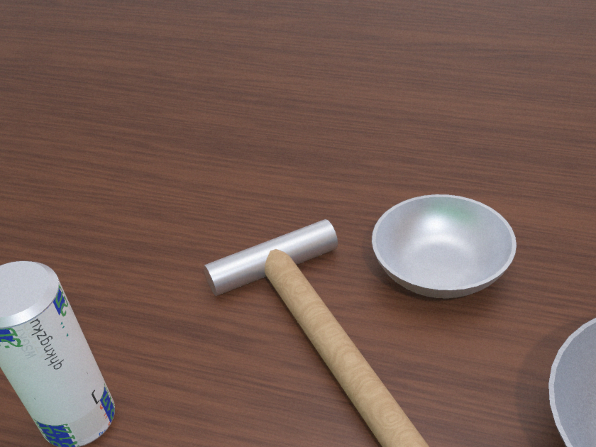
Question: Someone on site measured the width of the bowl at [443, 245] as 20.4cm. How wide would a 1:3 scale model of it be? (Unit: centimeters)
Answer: 6.8 cm

